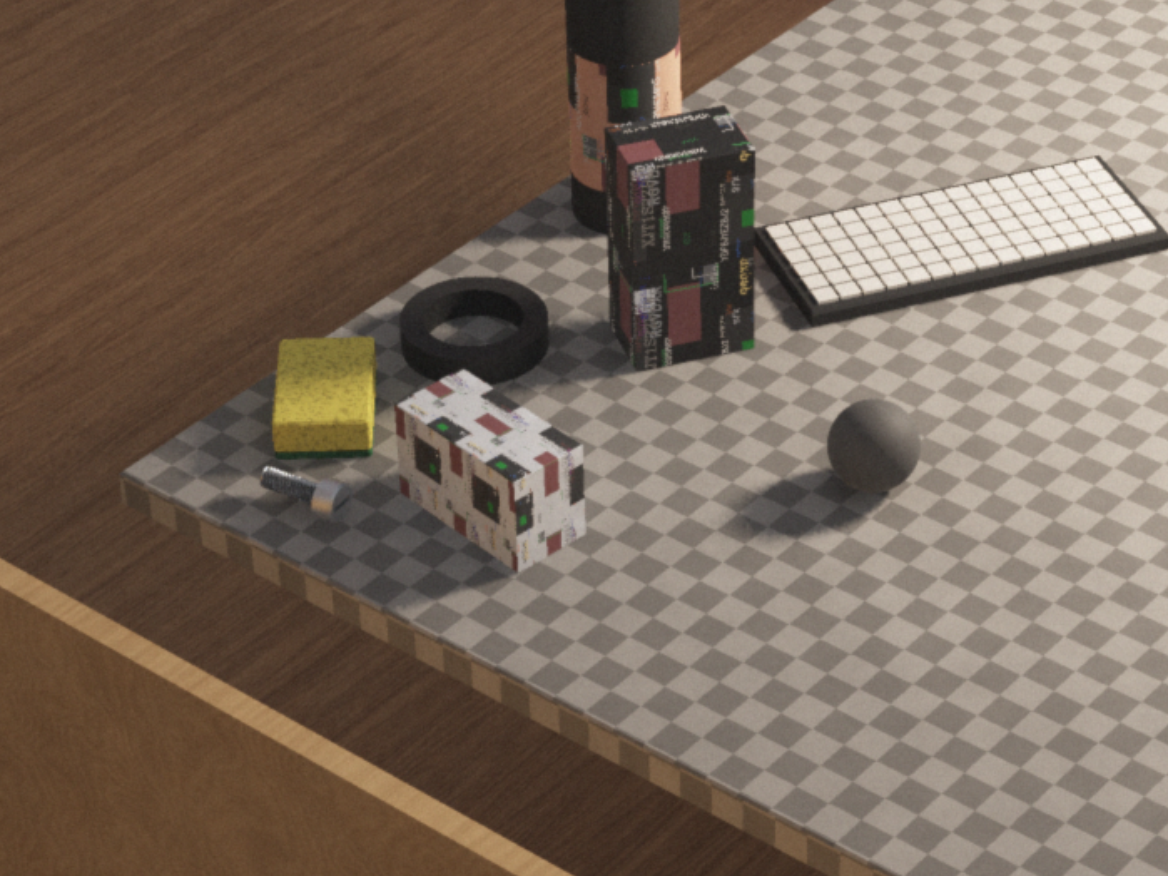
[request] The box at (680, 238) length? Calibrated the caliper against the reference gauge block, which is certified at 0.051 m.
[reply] 0.19 m
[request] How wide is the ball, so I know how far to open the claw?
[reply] 0.06 m
